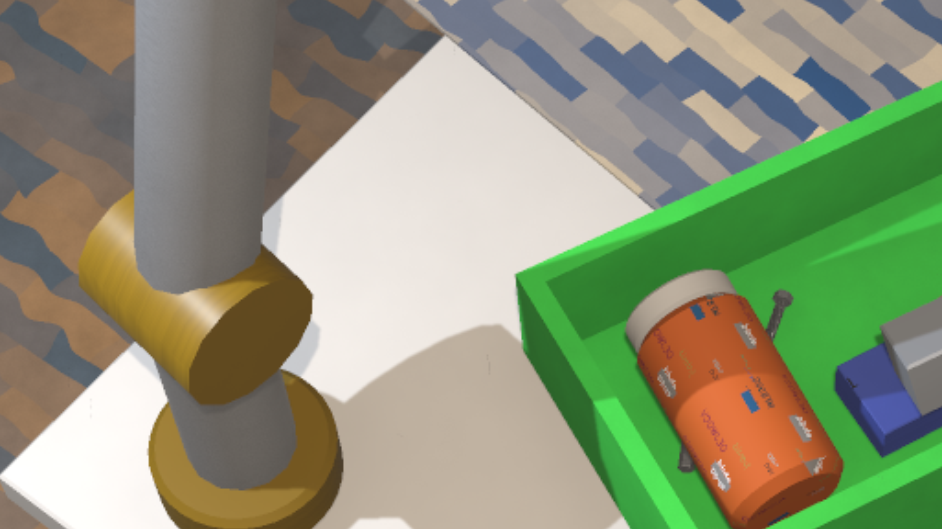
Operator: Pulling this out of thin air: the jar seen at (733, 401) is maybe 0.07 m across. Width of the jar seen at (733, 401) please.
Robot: About 0.06 m across.
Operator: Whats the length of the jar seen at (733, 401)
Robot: 0.13 m or so.
